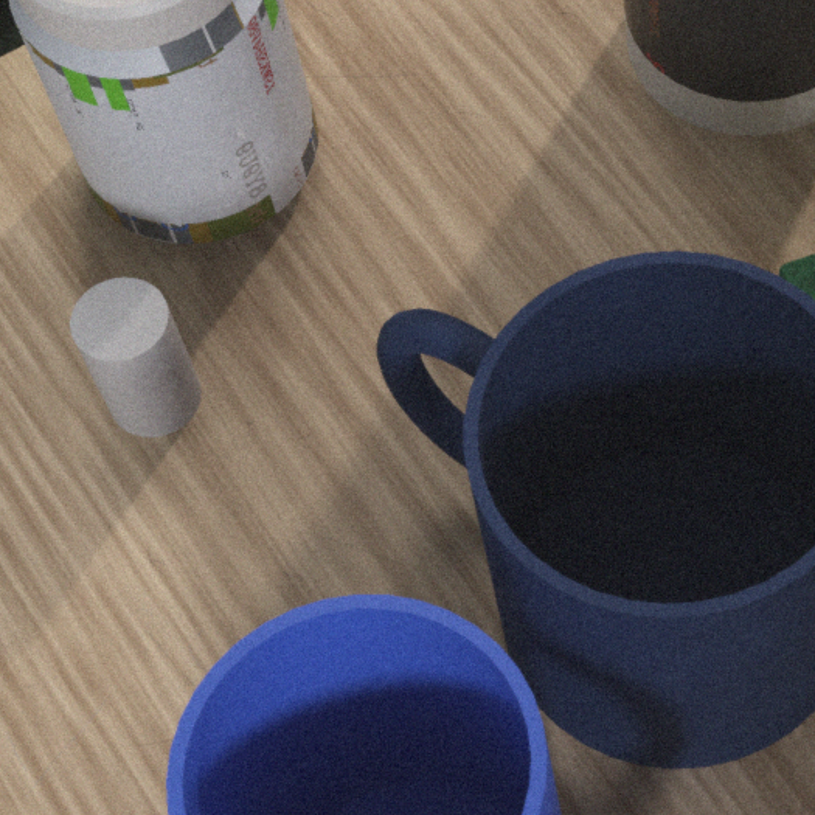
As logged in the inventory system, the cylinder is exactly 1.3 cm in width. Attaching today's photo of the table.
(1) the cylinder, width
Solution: 1.3 cm
